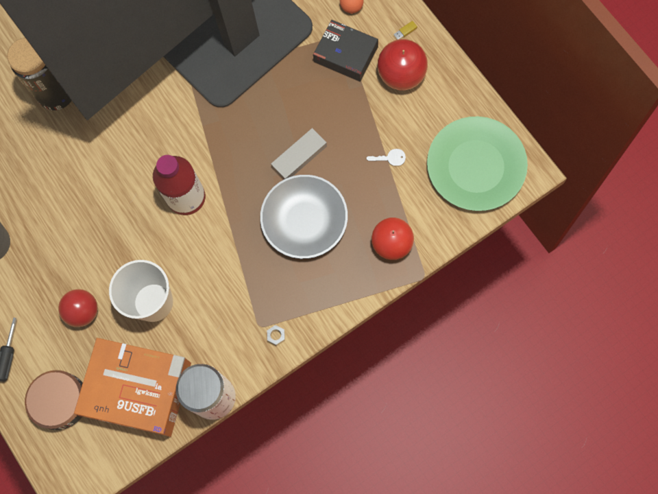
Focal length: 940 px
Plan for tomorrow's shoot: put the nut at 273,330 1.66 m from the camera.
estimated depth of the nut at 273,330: 1.42 m.
